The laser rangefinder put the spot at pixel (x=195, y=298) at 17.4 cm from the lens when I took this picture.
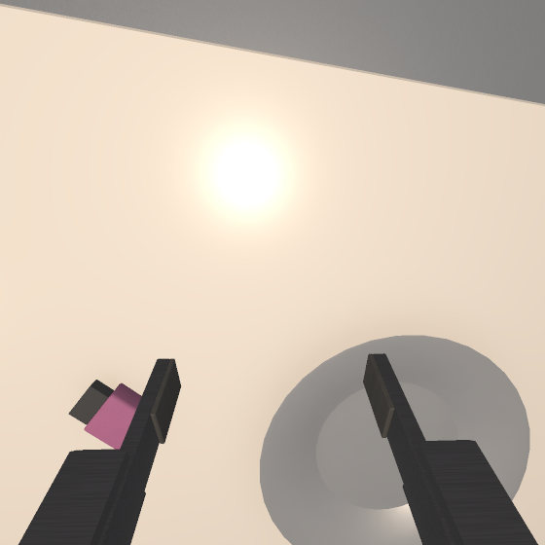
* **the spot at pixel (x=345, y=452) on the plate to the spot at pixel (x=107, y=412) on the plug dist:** 14.5 cm
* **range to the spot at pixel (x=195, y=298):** 17.4 cm
